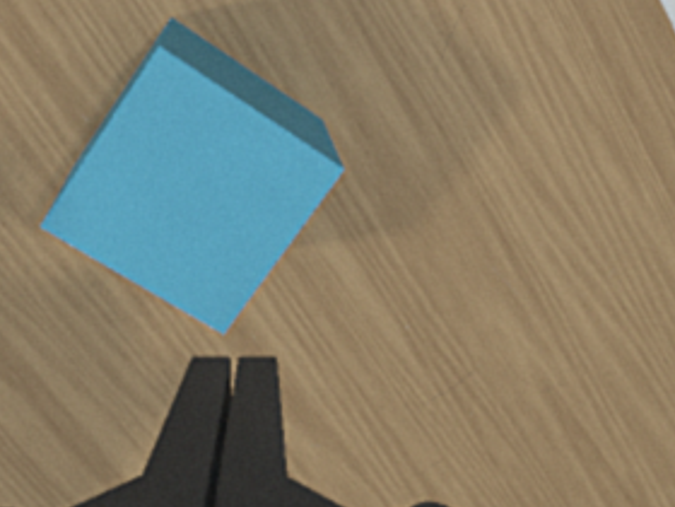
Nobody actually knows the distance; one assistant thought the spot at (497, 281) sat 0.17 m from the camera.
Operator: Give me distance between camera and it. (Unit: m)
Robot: 0.283 m
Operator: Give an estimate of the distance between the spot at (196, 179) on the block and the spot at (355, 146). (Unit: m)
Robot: 0.067 m
